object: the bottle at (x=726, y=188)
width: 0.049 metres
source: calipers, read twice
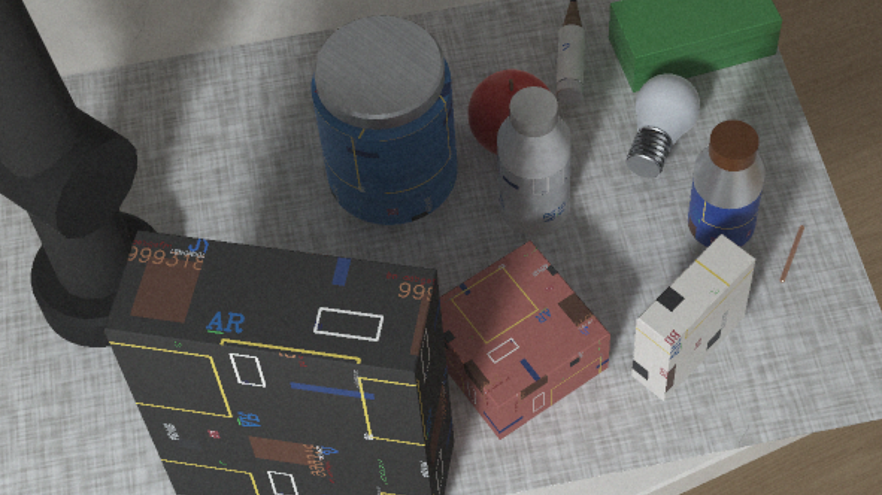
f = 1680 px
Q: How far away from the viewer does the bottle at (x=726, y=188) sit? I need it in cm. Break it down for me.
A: True span ≈ 4.9 cm (from the question)
Endpoints: (693, 183), (759, 193)
Apparent span = sqrt((759 - 693)^2 + (193 - 183)^2) = 67 px
Depth = focal length * true span / apparent span = 1680 * 4.9 / 67 = 122.9 cm
